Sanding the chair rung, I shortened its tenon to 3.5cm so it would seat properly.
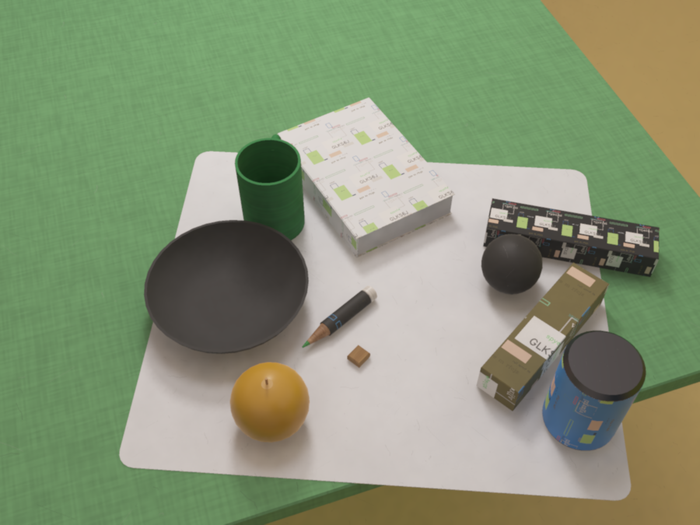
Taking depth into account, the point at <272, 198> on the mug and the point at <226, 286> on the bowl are 11.4cm apart.
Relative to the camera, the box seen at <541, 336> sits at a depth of 83.8cm.
